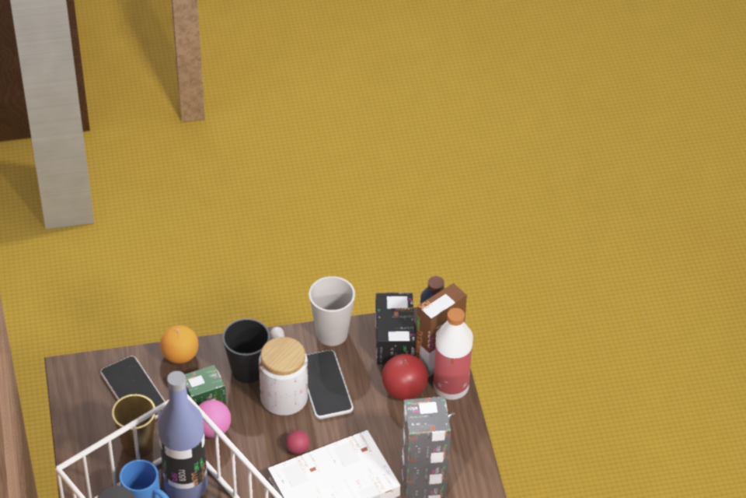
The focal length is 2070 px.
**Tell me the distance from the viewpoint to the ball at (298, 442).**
3.63 meters

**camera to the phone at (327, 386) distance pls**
3.76 meters

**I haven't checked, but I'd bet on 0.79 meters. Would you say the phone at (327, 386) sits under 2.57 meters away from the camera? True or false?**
false

